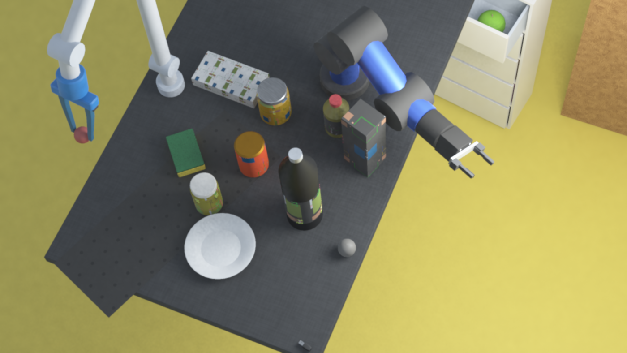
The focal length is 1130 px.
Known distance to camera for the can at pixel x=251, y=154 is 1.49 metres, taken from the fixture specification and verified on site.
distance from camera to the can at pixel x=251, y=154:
1.49 metres
